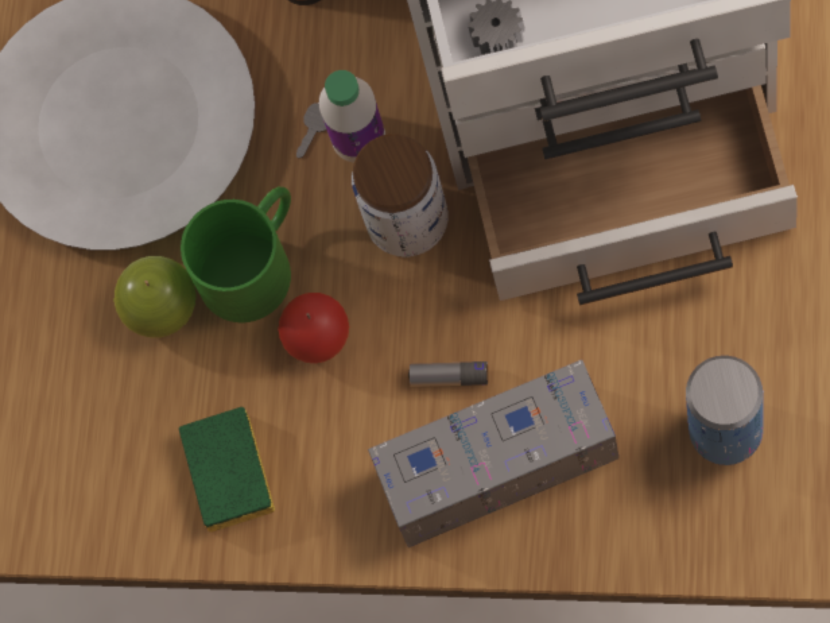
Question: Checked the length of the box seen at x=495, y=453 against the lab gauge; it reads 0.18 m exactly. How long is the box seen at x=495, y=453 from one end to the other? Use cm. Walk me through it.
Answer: Actual size ≈ 18.0 cm (from the question)
Answer: 18.0 cm
